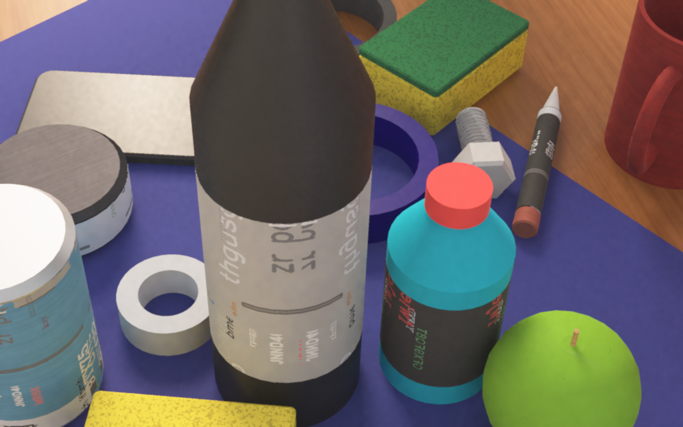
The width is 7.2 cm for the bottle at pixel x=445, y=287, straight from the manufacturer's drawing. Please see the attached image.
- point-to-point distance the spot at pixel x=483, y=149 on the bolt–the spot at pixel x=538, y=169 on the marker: 4.7 cm
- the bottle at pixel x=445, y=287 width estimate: 7.2 cm
